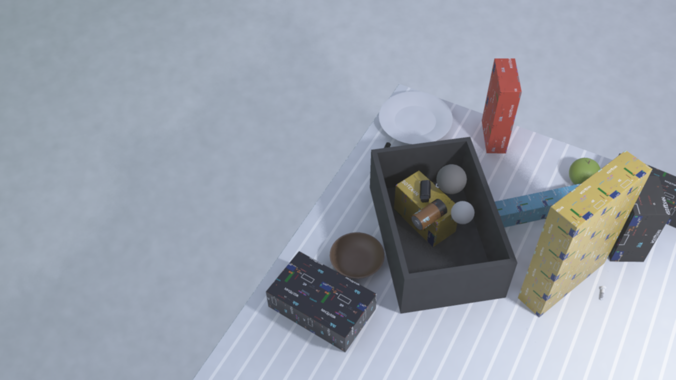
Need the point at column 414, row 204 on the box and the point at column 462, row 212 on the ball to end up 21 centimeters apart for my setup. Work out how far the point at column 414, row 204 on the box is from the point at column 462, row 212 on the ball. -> 10.3 centimeters
